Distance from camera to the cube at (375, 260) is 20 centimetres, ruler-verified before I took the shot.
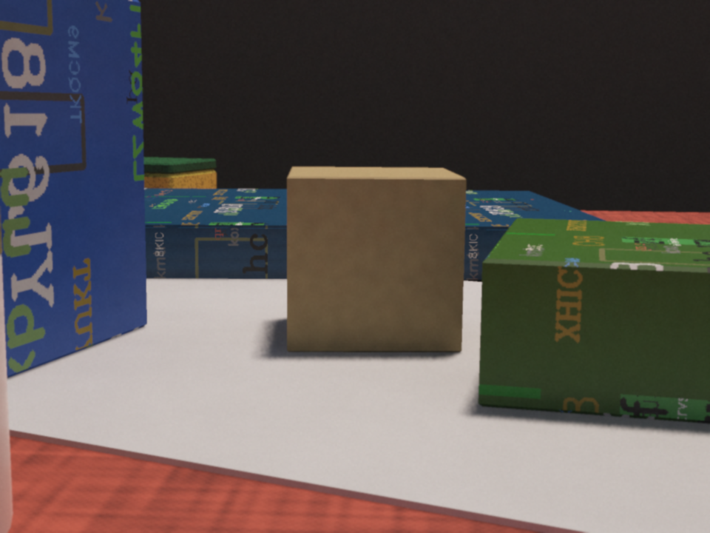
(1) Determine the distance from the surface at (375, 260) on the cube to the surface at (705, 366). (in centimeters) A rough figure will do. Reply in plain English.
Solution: It comes to 7 centimetres.
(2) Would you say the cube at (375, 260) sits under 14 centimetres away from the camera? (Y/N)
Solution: N.
